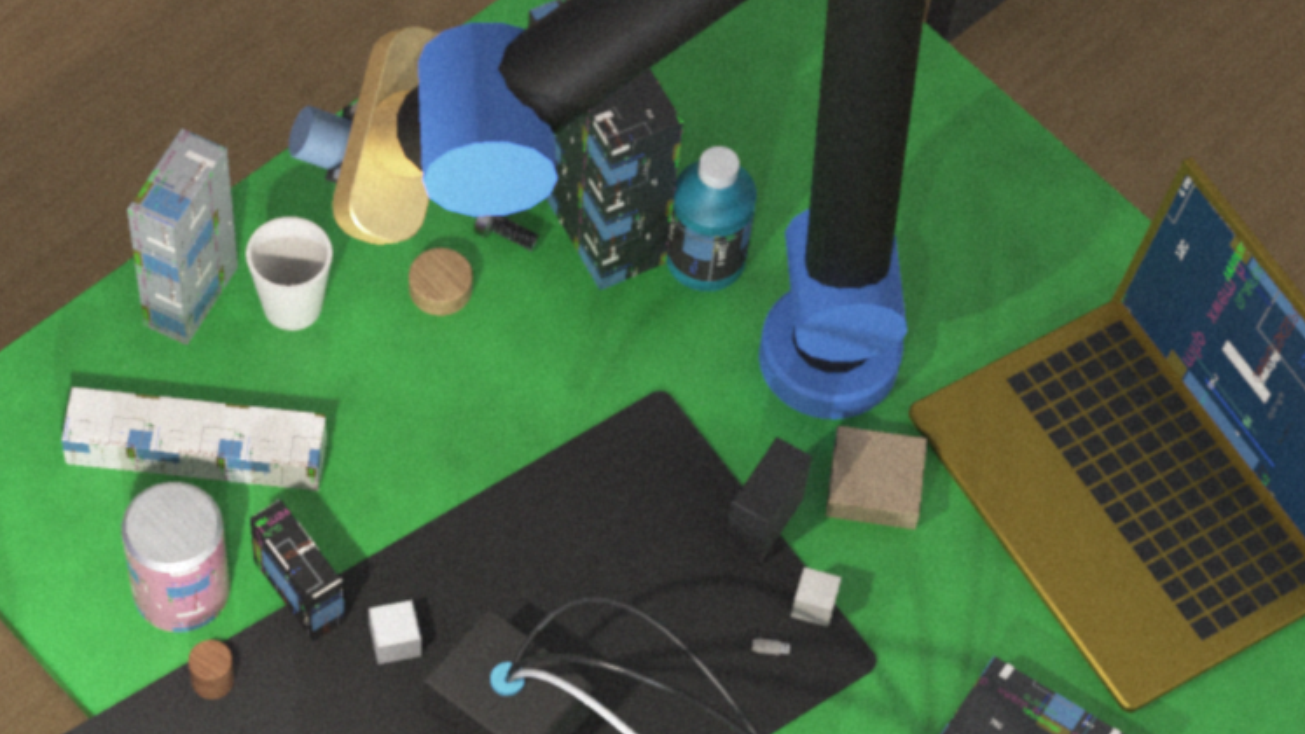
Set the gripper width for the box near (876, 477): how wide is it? 0.07 meters
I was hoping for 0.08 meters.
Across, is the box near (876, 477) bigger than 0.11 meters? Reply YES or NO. NO
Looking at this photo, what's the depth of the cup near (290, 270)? 2.61 meters
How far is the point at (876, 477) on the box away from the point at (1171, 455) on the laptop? 0.24 meters
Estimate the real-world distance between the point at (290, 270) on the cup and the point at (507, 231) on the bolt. 0.18 meters
